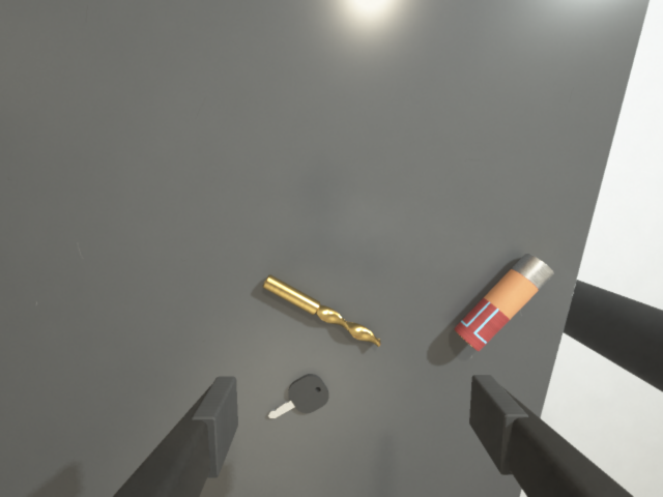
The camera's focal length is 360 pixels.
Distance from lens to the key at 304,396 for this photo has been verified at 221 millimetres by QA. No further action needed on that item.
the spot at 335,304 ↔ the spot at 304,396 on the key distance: 60 millimetres
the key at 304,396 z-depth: 221 millimetres
